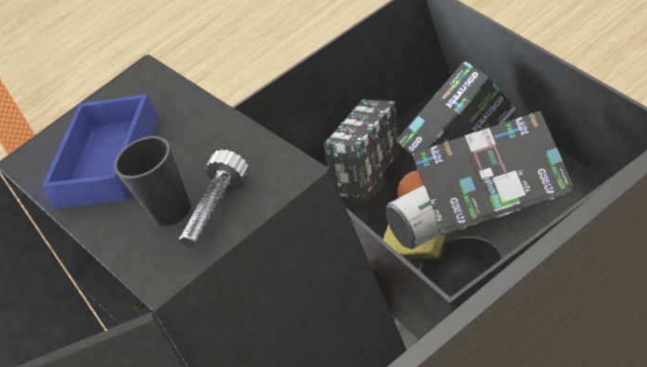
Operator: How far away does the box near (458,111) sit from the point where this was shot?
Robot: Along the camera's viewing axis, the box near (458,111) is 6.2 ft out.
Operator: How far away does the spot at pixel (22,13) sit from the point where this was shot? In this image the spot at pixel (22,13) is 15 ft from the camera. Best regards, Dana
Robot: Along the camera's viewing axis, the spot at pixel (22,13) is 15 ft out.
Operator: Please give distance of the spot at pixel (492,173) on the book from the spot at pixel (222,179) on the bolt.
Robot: From the spot at pixel (492,173) on the book to the spot at pixel (222,179) on the bolt it is 1.6 ft.
